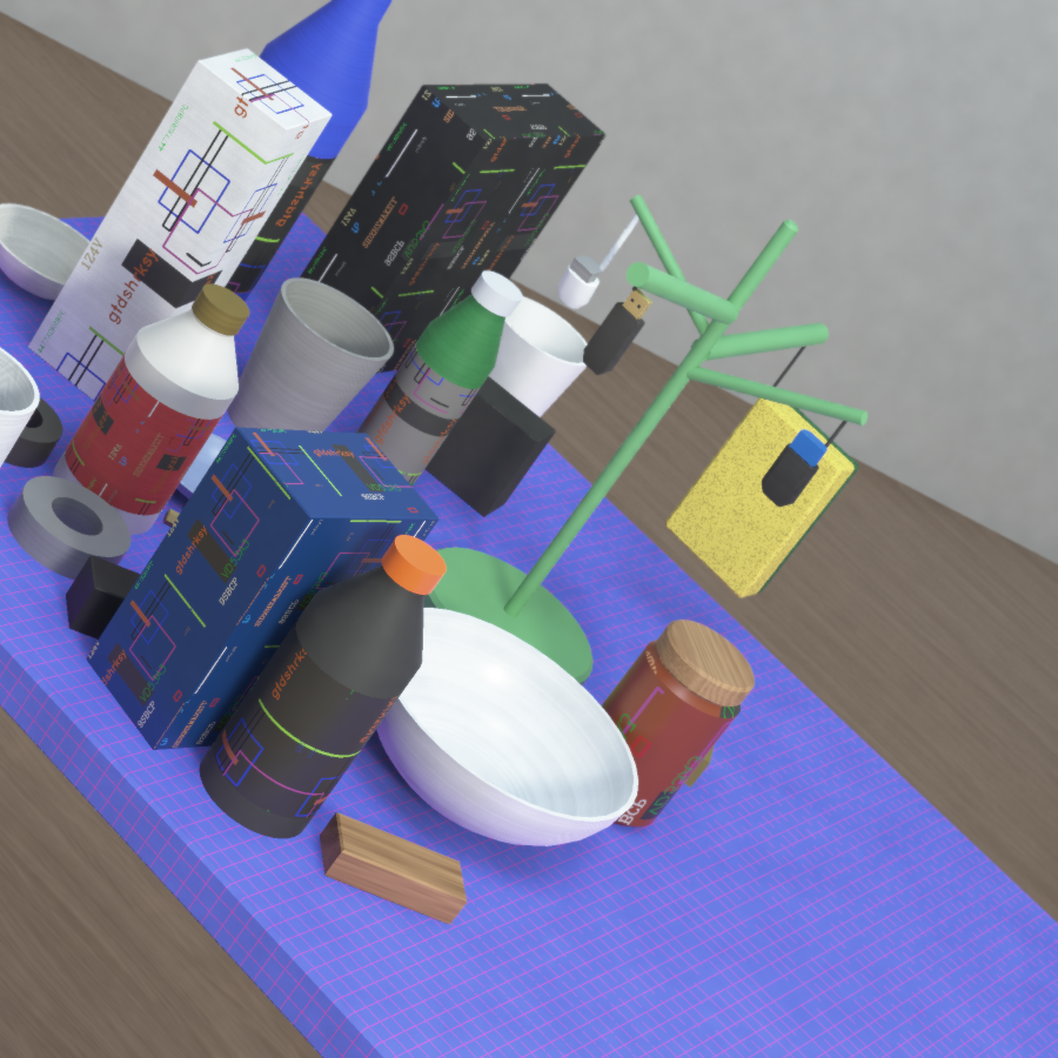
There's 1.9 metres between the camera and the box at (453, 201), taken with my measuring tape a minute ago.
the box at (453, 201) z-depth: 1.9 metres
